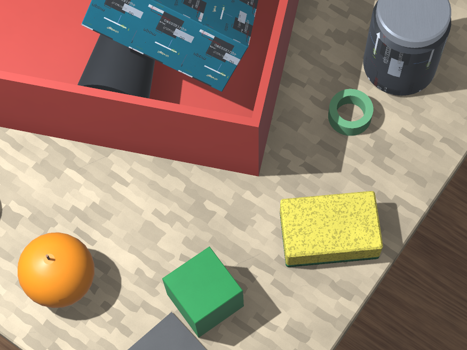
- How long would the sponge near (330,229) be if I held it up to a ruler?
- 10.2 cm.
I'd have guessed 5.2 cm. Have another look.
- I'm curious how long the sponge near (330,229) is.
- 10.2 cm.
